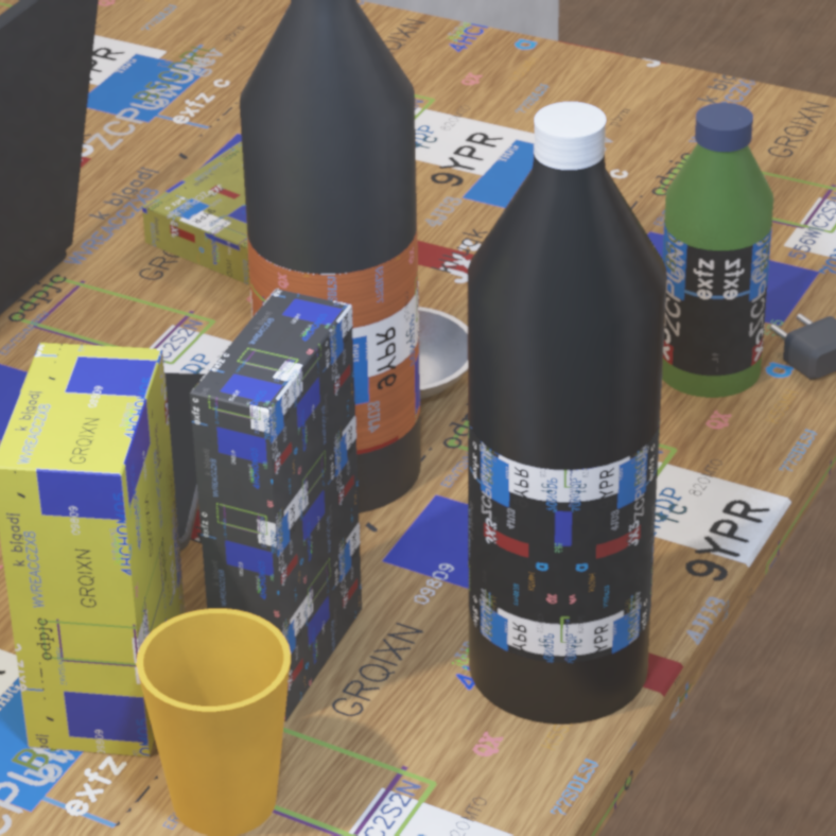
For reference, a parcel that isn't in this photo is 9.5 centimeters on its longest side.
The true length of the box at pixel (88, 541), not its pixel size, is 20 centimeters.
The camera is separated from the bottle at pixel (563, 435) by 118 centimeters.
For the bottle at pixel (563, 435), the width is 8.6 centimeters.
